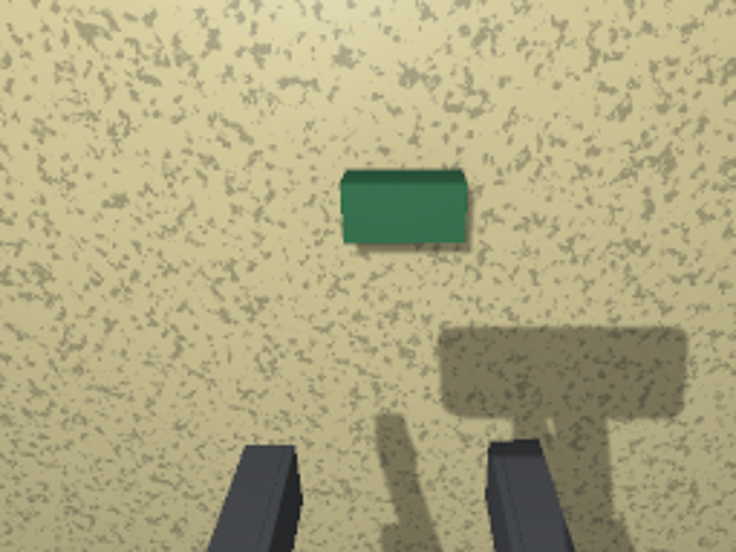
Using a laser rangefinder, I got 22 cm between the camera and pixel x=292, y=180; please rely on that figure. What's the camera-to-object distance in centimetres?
22
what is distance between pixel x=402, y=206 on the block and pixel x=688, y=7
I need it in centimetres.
11.2
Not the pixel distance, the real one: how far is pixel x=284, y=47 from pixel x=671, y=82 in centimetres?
13.1
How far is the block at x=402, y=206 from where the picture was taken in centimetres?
19.6
